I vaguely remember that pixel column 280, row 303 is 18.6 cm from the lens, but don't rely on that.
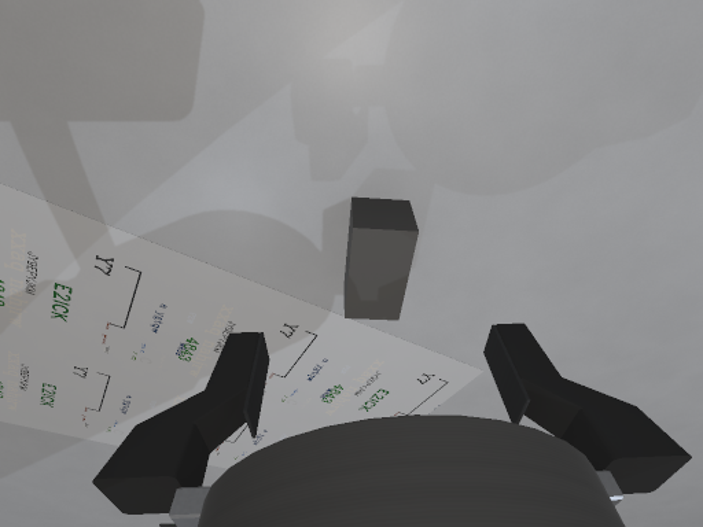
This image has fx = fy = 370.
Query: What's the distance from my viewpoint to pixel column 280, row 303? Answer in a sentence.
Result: The distance between the lens and pixel column 280, row 303 is 19.6 cm.
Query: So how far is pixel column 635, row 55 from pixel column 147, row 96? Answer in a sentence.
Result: The distance from pixel column 635, row 55 to pixel column 147, row 96 is 17.1 cm.
